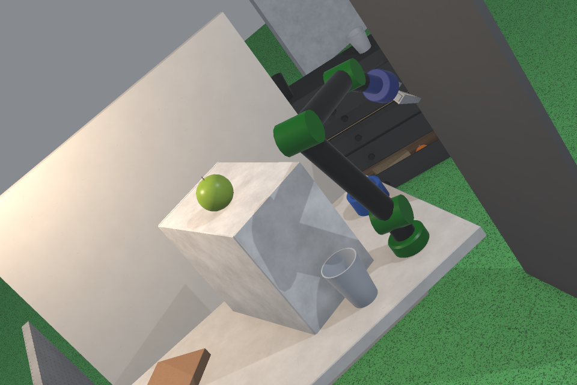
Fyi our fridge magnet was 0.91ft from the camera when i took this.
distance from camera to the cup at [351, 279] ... 5.4ft
